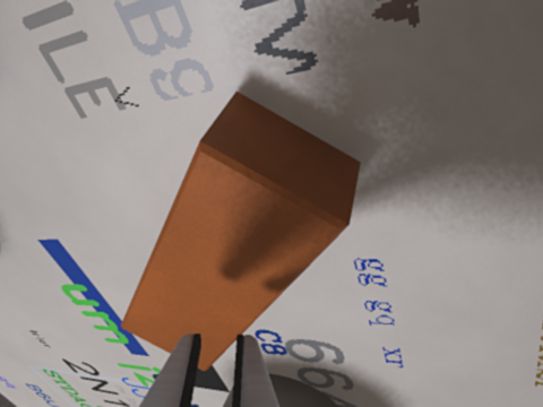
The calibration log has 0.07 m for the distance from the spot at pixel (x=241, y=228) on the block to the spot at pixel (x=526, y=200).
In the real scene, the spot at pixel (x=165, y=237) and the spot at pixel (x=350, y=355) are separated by 0.1 m, point to point.
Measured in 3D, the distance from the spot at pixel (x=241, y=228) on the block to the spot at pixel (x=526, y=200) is 0.07 m.
